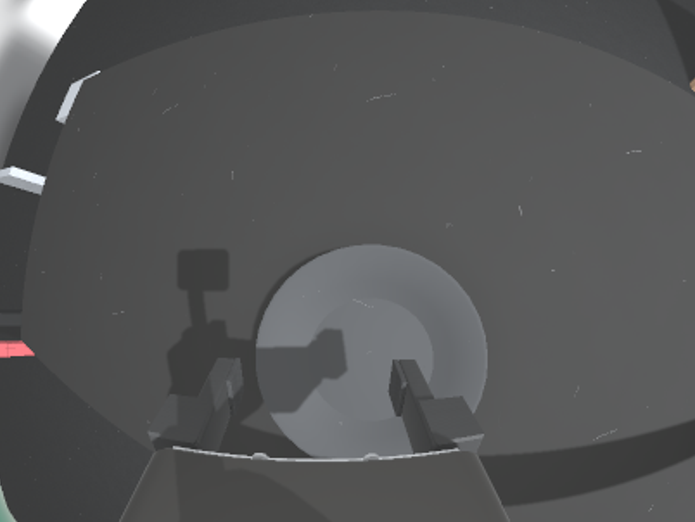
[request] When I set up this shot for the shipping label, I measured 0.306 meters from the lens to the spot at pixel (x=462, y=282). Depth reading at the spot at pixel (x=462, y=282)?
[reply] 0.306 meters
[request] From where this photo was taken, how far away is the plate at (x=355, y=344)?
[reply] ~0.314 meters
